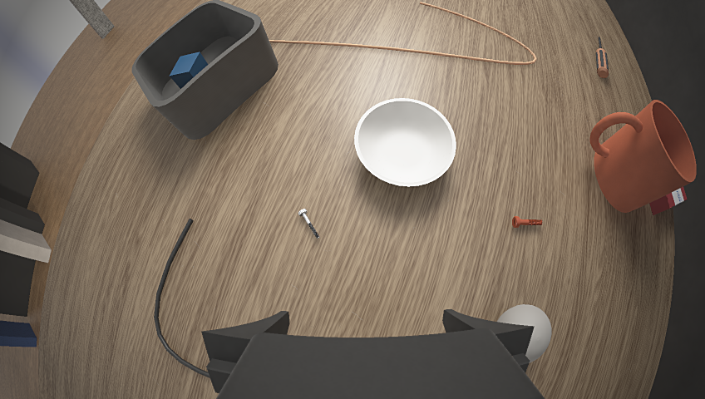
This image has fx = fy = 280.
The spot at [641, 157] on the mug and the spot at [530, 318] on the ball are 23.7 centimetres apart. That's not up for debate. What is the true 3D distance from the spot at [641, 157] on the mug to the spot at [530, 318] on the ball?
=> According to the information above, 23.7 centimetres.
